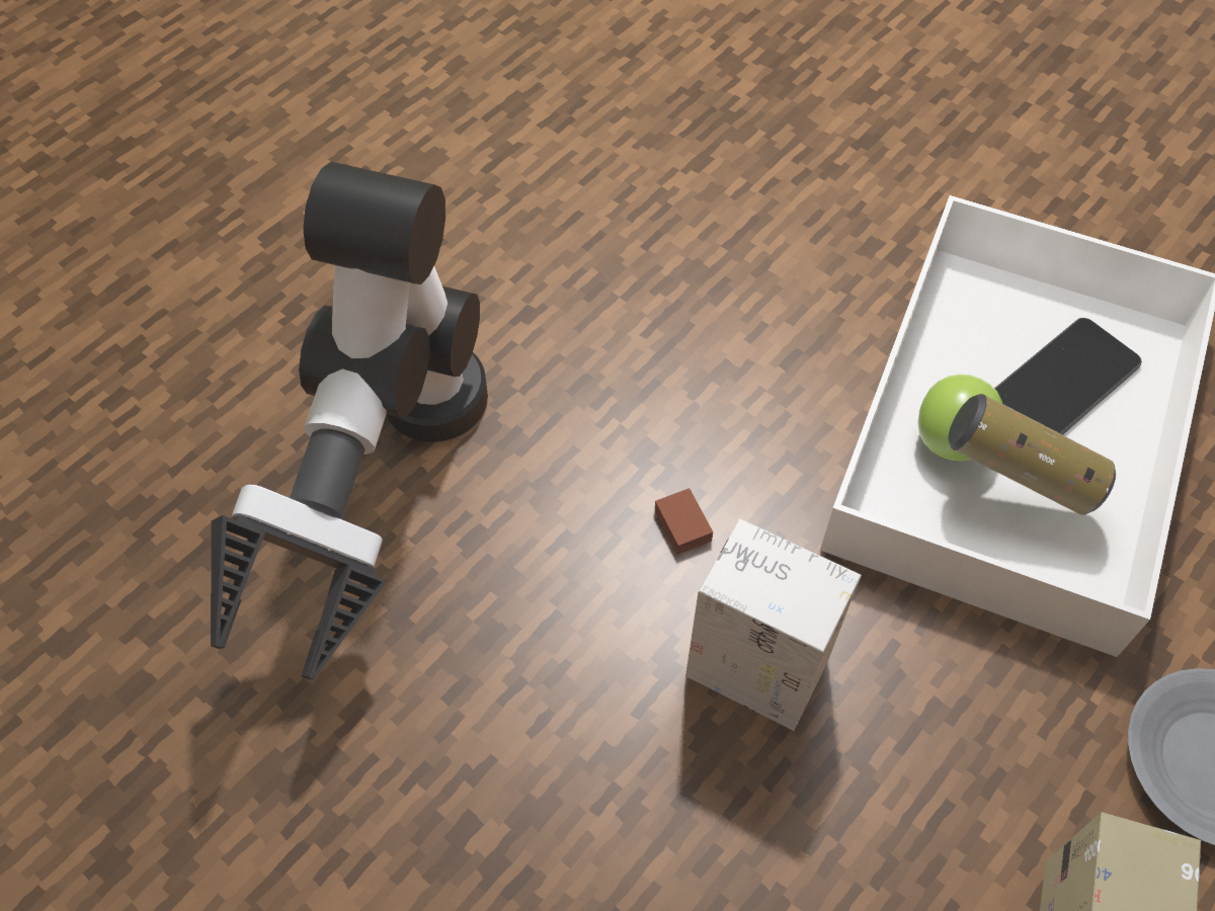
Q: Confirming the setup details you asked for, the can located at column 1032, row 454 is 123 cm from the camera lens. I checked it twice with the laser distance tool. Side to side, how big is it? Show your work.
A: Distance = 123.0 cm (given)
Edges: (1018, 482), (1046, 427)
Apparent size = √((1046 − 1018)² + (482 − 427)²) = 62 px
Focal length ≈ 1270 px
Actual size = distance × apparent size ÷ focal length = 123.0 × 62 ÷ 1270 = 6.0 cm
